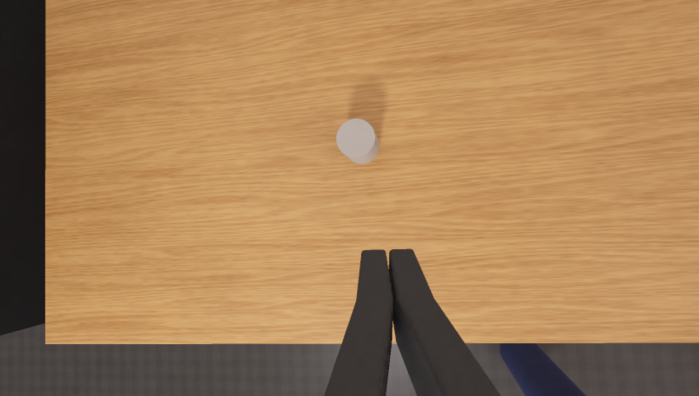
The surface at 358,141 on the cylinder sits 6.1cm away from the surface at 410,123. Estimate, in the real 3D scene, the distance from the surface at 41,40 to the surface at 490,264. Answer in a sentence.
From the surface at 41,40 to the surface at 490,264 it is 71.9cm.

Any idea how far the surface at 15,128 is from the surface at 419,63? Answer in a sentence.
The straight-line distance between the surface at 15,128 and the surface at 419,63 is 57.2cm.

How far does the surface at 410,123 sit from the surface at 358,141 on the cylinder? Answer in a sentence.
The surface at 358,141 on the cylinder and the surface at 410,123 are 6.1cm apart.

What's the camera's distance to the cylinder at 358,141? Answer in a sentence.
The cylinder at 358,141 is at a depth of 31.3cm.

